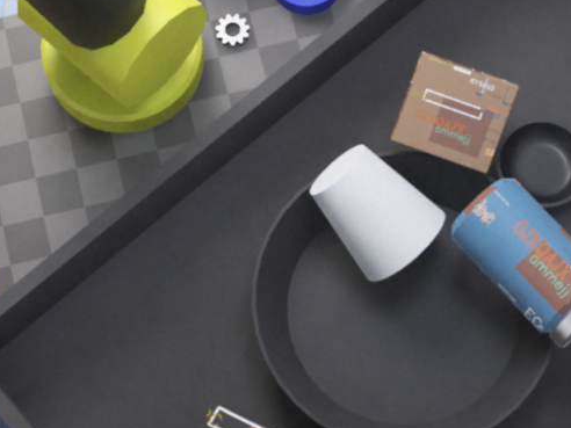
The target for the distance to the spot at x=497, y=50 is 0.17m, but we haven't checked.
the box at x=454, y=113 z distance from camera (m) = 1.24
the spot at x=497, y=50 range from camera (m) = 1.34
